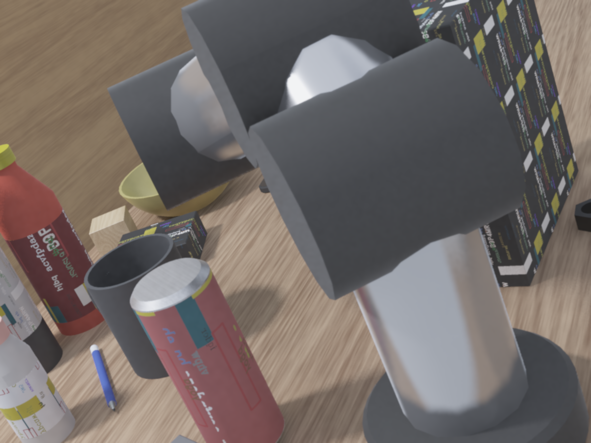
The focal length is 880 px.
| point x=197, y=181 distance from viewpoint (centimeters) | 60 |
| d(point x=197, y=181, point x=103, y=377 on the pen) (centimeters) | 22 |
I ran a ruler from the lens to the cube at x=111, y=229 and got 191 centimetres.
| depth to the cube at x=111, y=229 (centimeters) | 191 |
